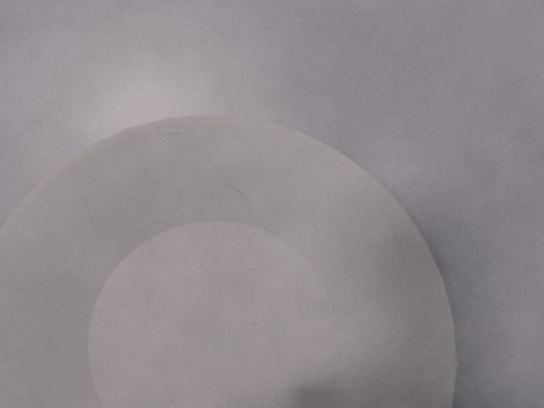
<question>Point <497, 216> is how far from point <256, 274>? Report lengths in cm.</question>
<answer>approximately 9 centimetres</answer>
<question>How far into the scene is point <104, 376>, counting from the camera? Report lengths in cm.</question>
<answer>approximately 20.2 centimetres</answer>
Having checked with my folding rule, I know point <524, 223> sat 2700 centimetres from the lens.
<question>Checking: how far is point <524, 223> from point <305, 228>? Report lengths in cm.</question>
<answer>approximately 8 centimetres</answer>
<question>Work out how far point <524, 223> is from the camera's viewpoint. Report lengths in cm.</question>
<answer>About 20.7 centimetres, going by the photo. Is 2700 centimetres a typo?</answer>
